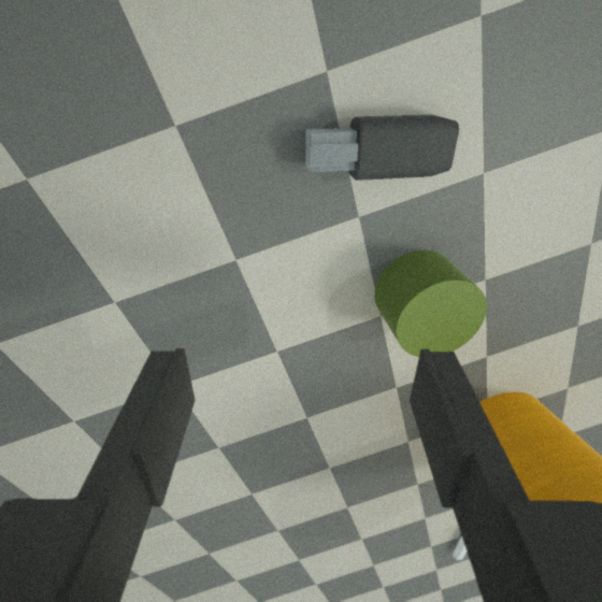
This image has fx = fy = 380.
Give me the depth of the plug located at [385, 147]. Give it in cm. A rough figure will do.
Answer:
Maybe 12 cm.
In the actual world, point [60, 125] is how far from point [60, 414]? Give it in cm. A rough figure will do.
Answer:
approx 12 cm
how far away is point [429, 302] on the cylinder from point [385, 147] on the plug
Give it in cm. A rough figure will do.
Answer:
It comes to 6 cm.
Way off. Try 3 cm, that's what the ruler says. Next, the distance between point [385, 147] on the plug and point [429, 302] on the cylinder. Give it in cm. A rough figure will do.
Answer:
I'll go with the given 3 cm.
